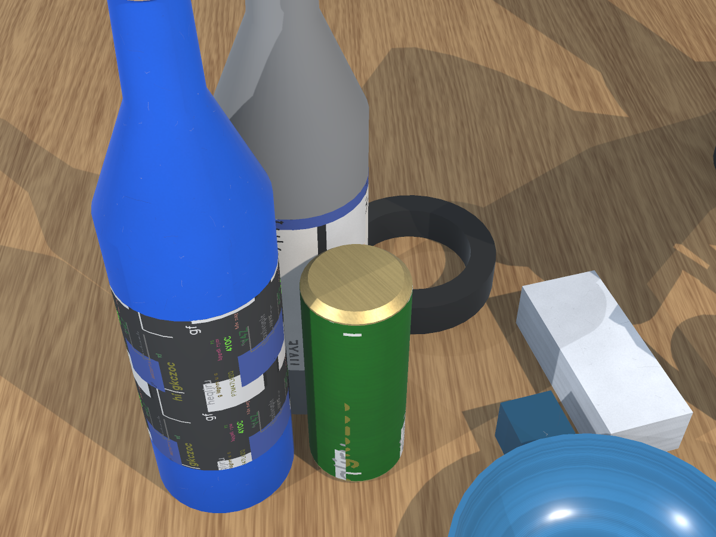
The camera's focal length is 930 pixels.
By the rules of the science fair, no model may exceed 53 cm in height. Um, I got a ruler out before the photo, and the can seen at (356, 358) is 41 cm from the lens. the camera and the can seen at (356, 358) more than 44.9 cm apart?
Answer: Nope.
